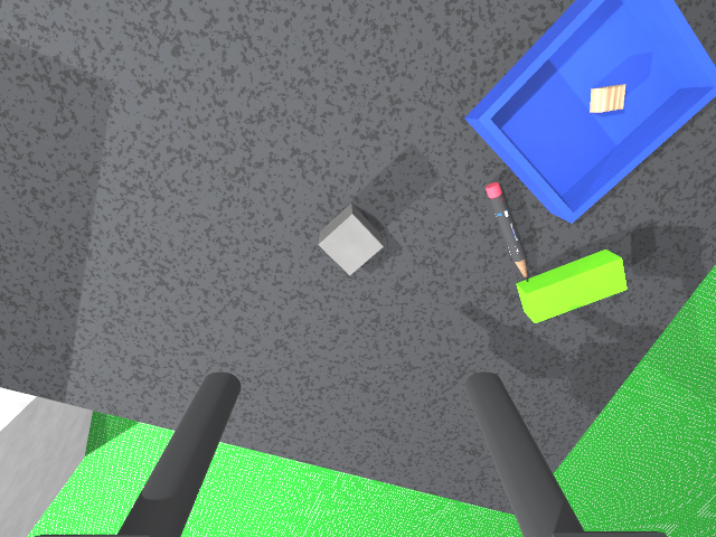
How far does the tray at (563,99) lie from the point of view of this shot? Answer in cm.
Measured from the camera, the tray at (563,99) is 38.9 cm away.

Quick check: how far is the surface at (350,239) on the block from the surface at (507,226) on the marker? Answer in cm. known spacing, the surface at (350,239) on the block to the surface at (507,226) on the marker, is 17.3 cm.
The Euclidean distance from the surface at (350,239) on the block to the surface at (507,226) on the marker measures 17.3 cm.

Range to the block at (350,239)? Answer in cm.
The block at (350,239) has a depth from the camera of 39 cm.

